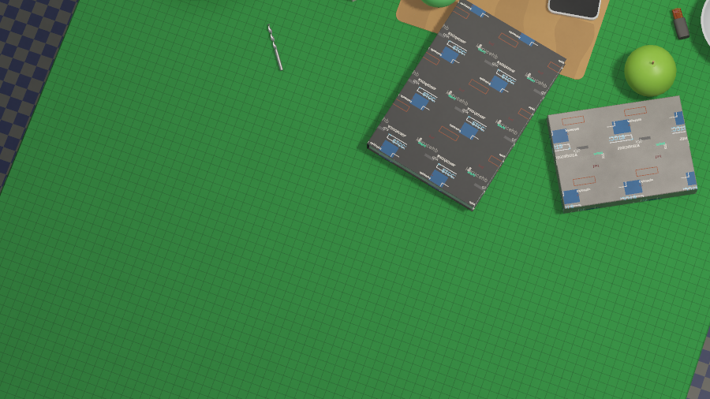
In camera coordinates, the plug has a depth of 3.95 m.
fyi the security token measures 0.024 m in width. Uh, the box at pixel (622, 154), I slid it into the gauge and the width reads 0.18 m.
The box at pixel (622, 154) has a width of 0.18 m.
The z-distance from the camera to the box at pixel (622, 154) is 3.85 m.
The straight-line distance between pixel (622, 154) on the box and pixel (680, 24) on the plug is 0.2 m.
